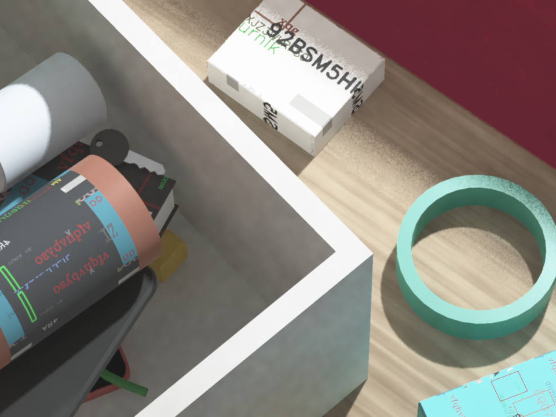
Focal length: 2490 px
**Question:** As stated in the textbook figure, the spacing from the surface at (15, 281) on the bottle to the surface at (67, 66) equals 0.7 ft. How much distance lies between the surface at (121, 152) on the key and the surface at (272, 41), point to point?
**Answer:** 0.7 ft

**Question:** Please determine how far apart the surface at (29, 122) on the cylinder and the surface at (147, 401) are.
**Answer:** 0.8 ft

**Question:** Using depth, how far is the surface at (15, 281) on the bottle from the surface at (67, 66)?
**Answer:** 0.7 ft

